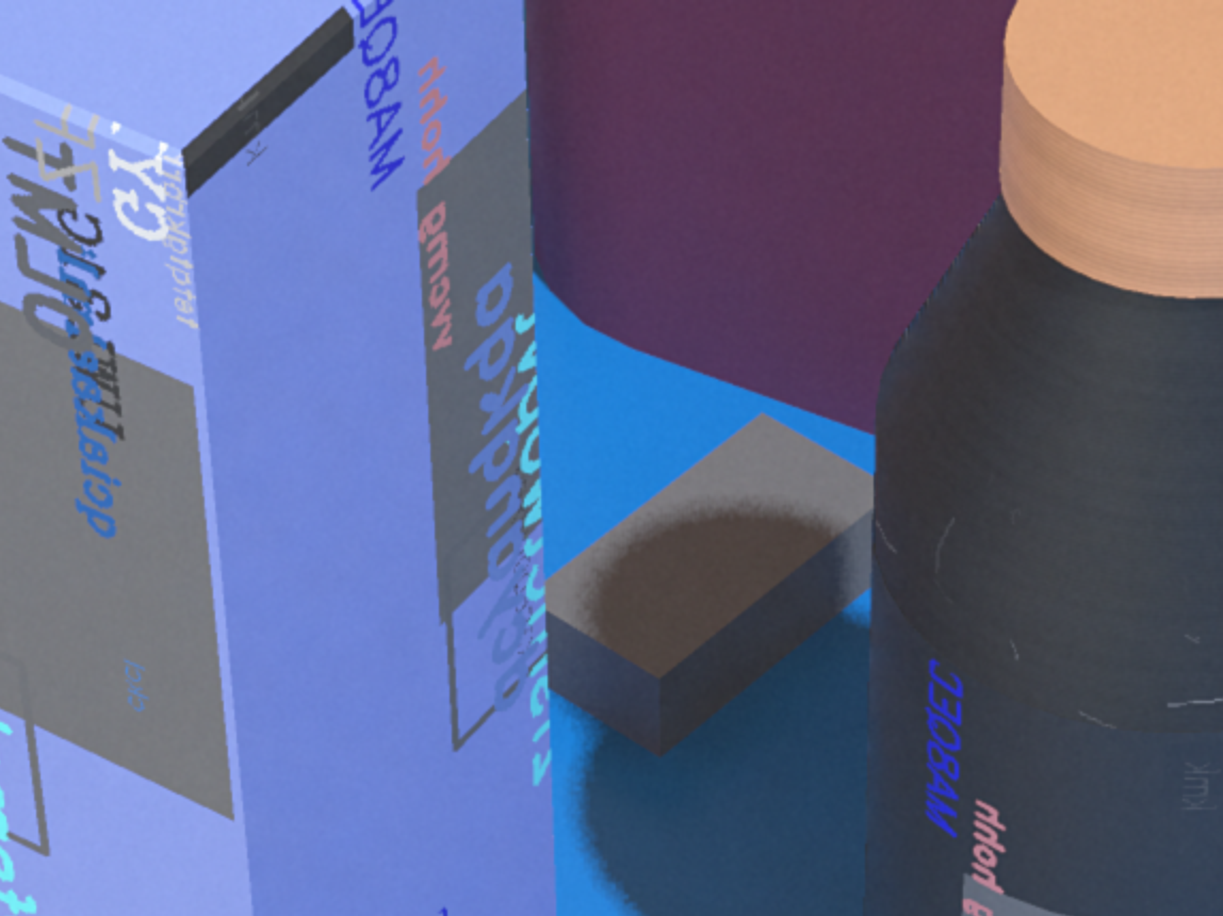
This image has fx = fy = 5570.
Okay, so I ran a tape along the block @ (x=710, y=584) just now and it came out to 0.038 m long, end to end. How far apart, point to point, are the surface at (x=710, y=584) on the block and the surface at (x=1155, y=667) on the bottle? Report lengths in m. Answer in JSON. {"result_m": 0.115}
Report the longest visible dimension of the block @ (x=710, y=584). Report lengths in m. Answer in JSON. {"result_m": 0.038}
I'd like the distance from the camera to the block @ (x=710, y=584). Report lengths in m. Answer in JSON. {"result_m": 0.549}
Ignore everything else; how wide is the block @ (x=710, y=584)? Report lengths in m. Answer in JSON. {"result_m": 0.02}
